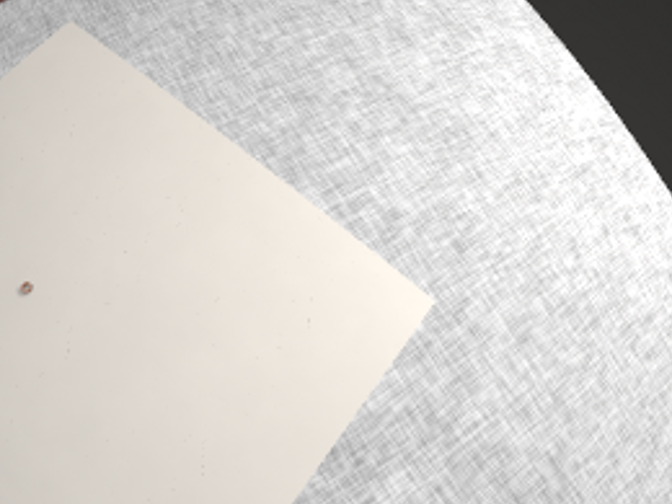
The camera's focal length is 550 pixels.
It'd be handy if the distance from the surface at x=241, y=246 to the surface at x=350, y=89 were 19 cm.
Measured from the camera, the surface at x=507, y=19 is 69.8 cm away.
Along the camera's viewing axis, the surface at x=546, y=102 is 65.9 cm out.
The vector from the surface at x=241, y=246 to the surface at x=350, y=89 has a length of 22.1 cm.
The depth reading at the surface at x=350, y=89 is 60.1 cm.
